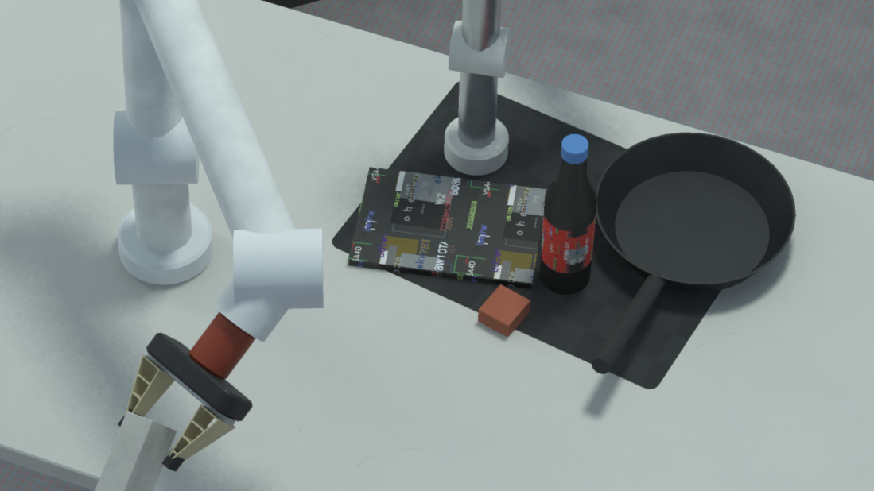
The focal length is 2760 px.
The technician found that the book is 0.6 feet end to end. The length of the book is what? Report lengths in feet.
0.6 feet
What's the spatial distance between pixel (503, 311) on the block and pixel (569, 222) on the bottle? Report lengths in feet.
0.4 feet
